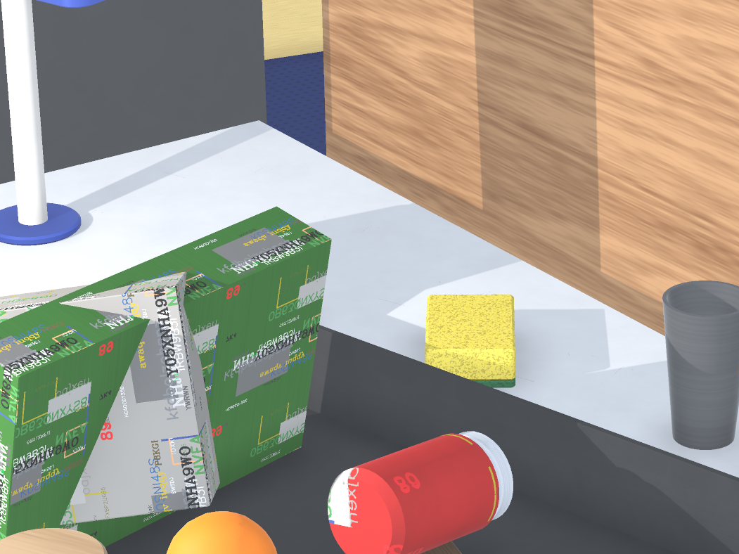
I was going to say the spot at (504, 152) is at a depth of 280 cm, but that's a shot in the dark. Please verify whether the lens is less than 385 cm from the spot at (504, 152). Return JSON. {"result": true}
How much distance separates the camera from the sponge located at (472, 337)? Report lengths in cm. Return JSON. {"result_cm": 214}
